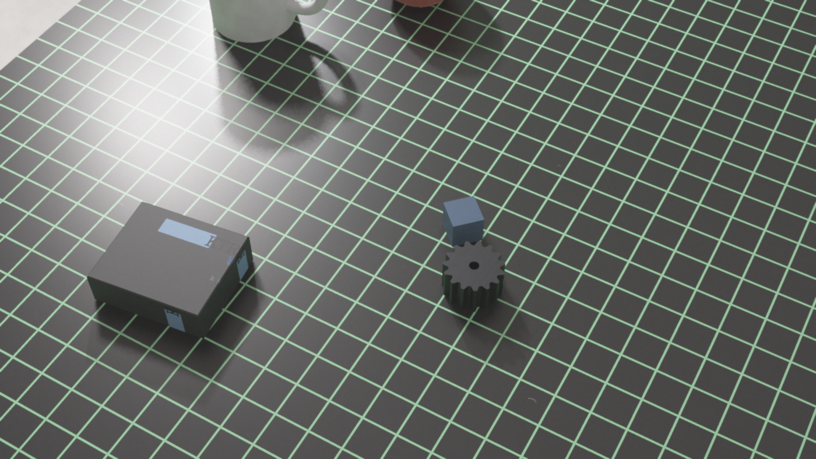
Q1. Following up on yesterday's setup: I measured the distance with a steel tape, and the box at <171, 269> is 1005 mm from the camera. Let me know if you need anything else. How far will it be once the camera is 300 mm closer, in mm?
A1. 705

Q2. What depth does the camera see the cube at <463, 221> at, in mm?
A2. 1049

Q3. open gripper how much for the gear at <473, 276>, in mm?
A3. 56

